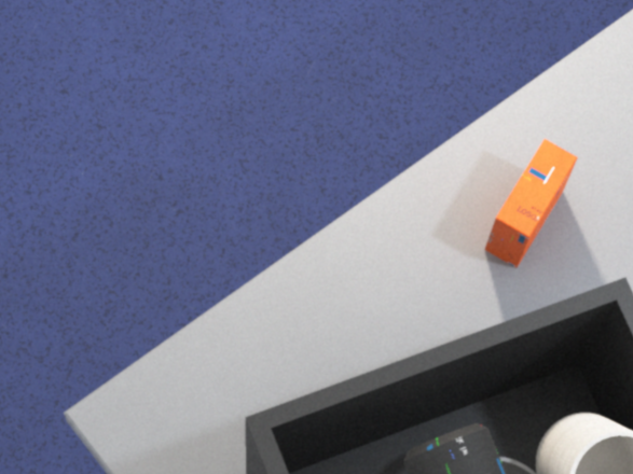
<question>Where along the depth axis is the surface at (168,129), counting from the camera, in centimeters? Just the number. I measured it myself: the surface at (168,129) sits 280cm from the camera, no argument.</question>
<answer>280</answer>
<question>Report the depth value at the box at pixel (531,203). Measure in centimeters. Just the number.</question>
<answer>181</answer>
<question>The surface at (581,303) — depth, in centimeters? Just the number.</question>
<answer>165</answer>
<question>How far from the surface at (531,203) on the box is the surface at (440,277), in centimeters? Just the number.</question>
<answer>13</answer>
